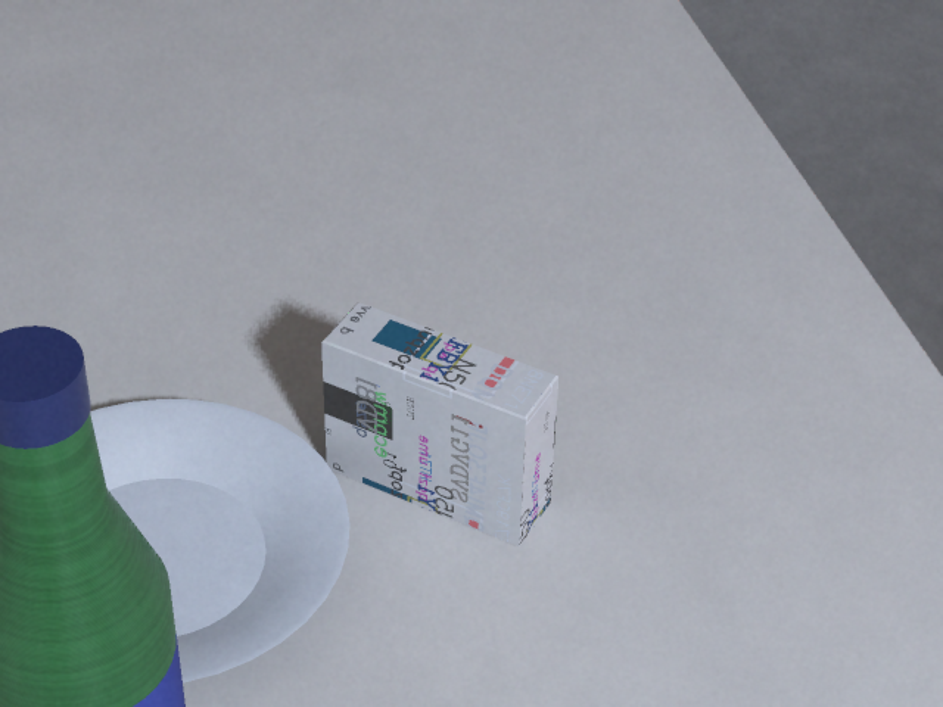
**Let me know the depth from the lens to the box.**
0.765 m

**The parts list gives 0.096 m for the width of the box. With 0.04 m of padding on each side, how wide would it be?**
0.176 m

